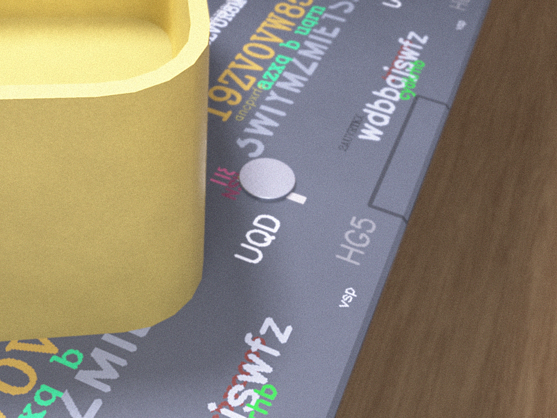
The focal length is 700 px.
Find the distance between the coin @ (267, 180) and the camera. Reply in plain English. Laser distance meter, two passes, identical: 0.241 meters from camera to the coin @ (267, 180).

From what you told me, 0.241 meters.

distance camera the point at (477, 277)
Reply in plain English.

1.036 meters.

